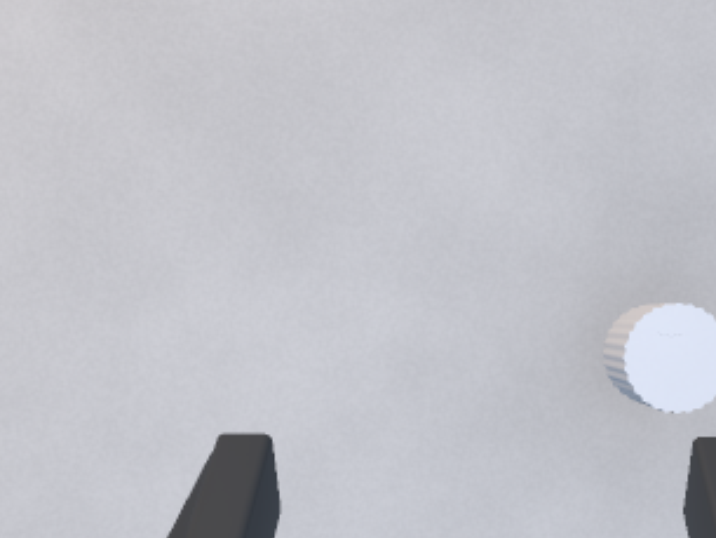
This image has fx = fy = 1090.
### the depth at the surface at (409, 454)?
Close to 17 centimeters.

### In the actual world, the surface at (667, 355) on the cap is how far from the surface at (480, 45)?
About 5.7 centimeters.

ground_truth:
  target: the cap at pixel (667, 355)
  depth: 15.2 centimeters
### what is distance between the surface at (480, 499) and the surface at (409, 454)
1.3 centimeters

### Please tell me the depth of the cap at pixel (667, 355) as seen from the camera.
That's 15.2 centimeters.

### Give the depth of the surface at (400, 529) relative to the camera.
That's 17 centimeters.

